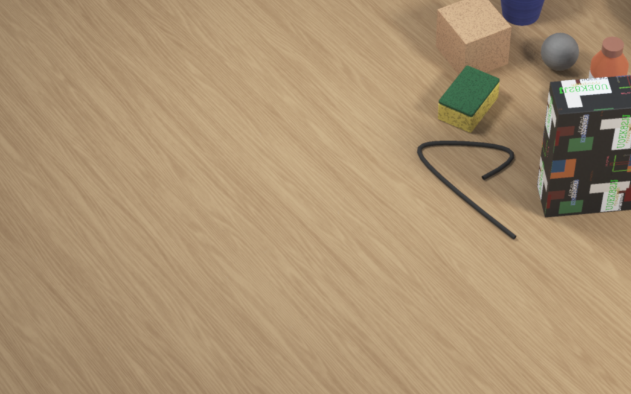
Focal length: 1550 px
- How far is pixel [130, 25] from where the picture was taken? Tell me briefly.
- Depth: 242 cm.
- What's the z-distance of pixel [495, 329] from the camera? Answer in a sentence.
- That's 203 cm.
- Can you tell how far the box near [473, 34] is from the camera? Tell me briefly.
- Close to 227 cm.
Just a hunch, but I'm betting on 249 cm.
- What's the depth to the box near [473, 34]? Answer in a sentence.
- The depth is 227 cm.
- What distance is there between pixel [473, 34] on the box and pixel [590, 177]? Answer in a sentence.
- I get 31 cm.
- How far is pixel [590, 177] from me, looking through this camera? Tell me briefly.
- 209 cm from the camera.
